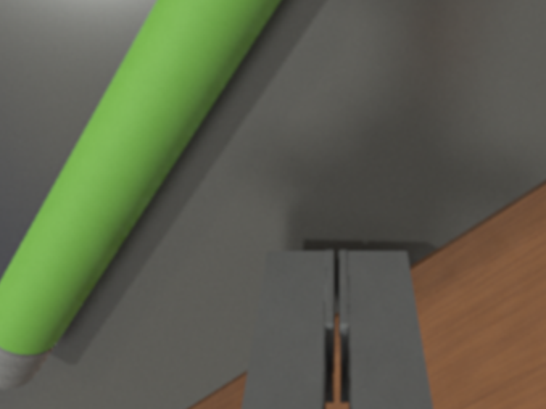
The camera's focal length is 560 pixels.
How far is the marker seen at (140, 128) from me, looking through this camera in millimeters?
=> 109 mm.
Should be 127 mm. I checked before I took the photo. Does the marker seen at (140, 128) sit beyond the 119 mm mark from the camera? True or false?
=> True.
